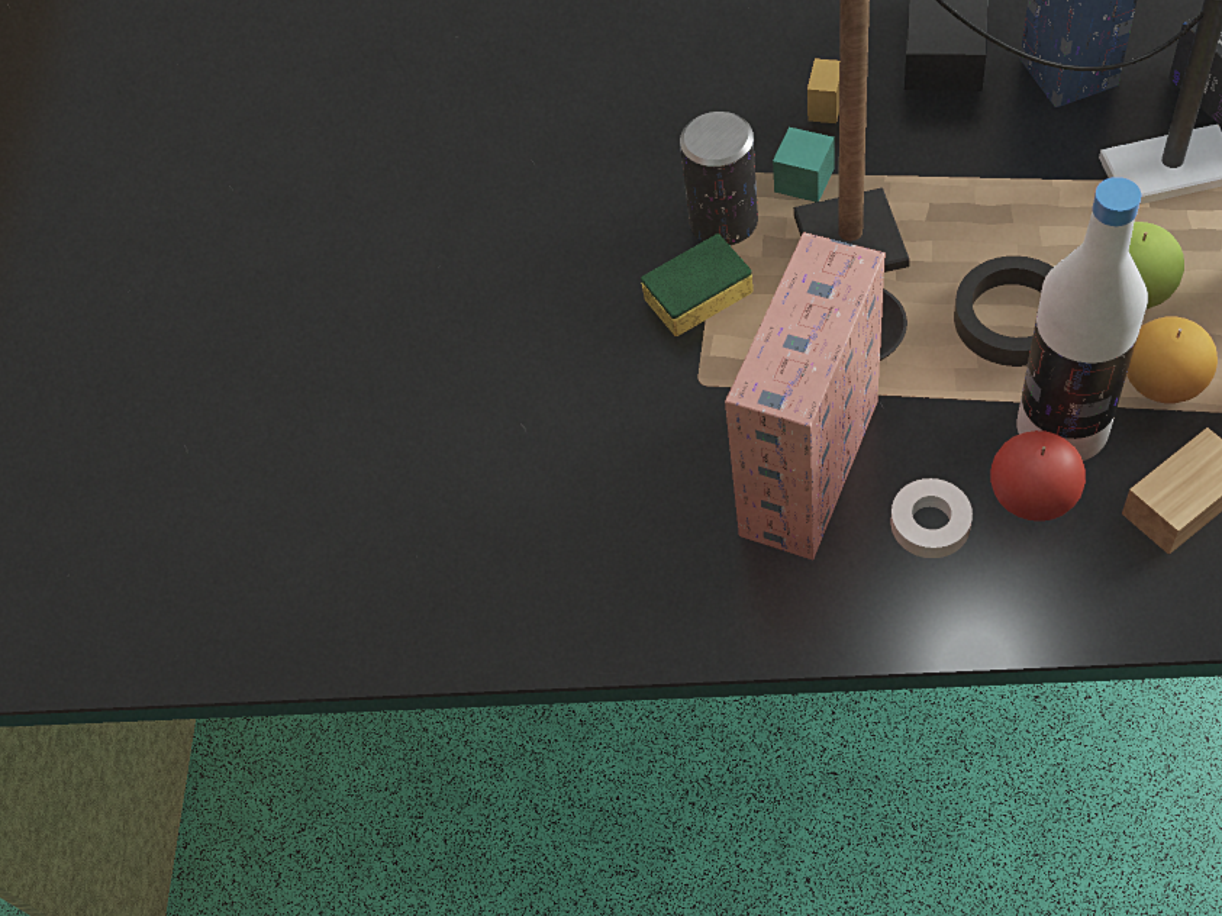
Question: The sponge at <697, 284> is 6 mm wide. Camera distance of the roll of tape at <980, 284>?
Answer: 137 centimetres

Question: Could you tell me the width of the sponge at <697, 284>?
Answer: 6 mm can't be right. It looks like about 6 centimetres.

